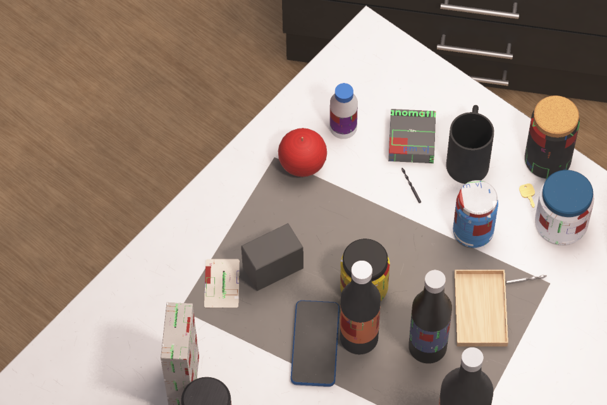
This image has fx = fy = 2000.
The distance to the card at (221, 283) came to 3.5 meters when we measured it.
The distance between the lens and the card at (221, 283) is 3.5 meters.
